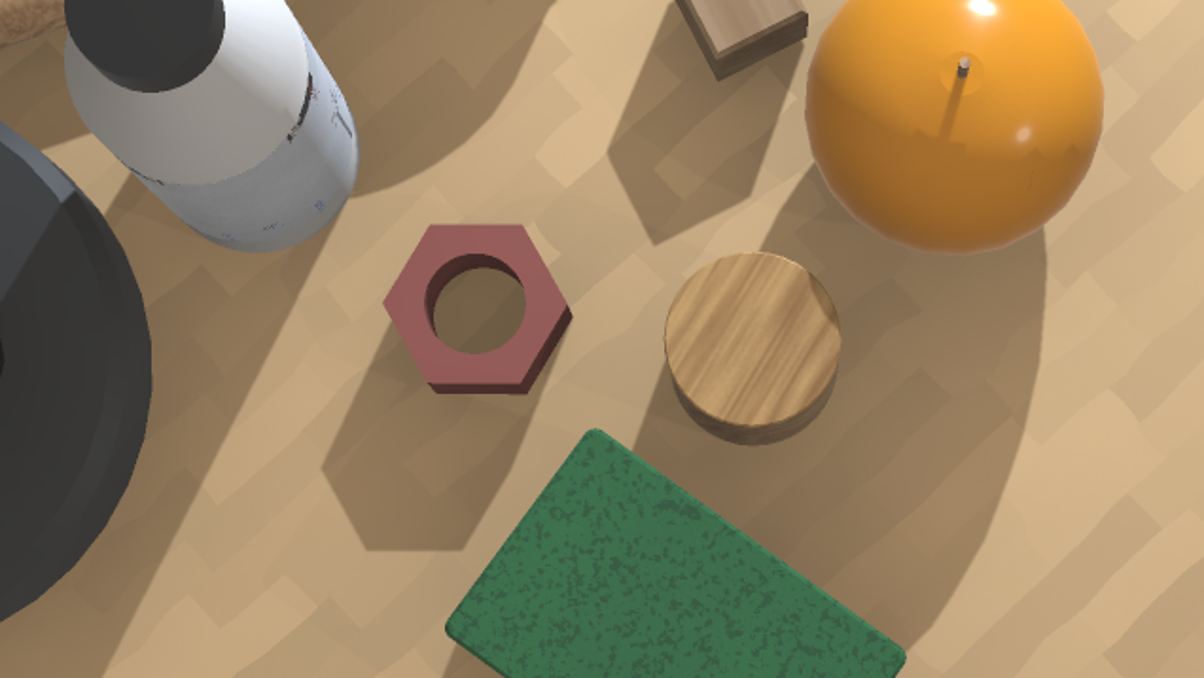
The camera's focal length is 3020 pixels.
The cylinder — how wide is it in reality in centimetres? about 4.1 cm
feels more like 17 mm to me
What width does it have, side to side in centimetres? about 4.1 cm
